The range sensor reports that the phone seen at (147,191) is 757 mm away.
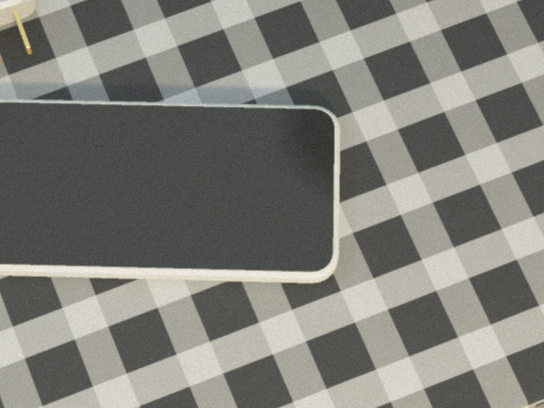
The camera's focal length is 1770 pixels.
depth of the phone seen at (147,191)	757 mm
